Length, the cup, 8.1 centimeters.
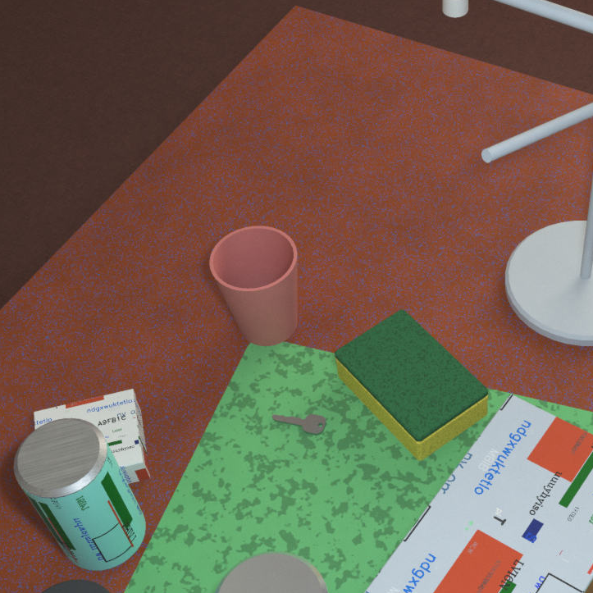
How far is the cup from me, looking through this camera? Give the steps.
Physical size: about 8.1 cm, as given
Endpoints: (253, 226), (253, 343)
Apparent size = 343 - 226 = 117 px
Focal length: about 1070 px
Distance from the camera = focal length * physical size / apparent size = 1070 * 8.1 / 117 = 74.1 cm
